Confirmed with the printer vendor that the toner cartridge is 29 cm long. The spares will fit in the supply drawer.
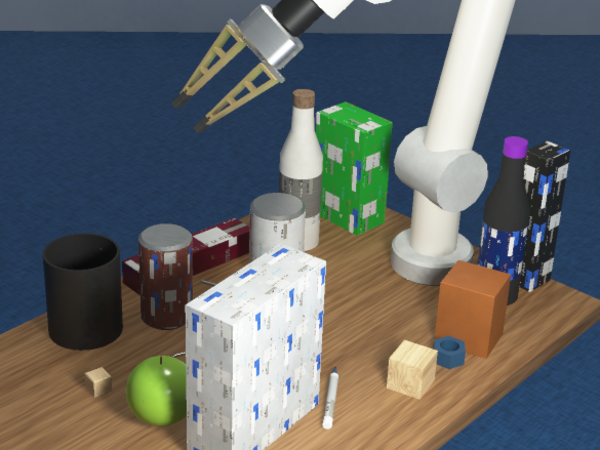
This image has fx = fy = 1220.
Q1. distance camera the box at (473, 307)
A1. Maybe 149 cm.

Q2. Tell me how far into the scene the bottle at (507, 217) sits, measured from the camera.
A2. Approximately 156 cm.

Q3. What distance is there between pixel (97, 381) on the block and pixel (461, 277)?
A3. About 46 cm apart.

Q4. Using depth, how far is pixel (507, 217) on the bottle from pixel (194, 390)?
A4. Just about 50 cm.

